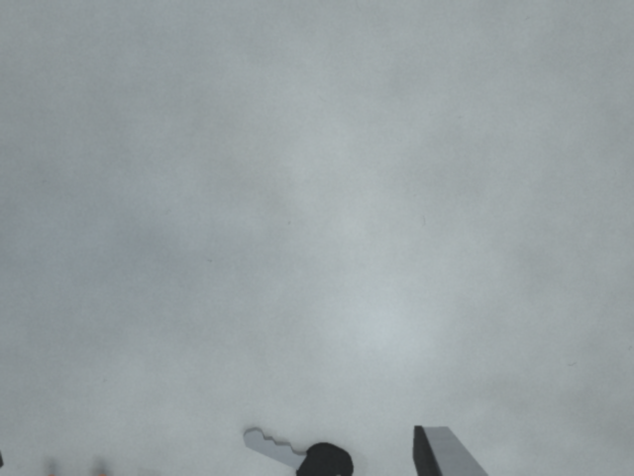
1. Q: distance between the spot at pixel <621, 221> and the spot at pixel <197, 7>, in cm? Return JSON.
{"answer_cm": 19}
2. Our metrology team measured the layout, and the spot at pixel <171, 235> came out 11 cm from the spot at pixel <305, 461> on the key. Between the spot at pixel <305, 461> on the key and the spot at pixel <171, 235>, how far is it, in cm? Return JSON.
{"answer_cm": 11}
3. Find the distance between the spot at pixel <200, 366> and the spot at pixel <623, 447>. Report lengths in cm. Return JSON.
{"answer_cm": 20.1}
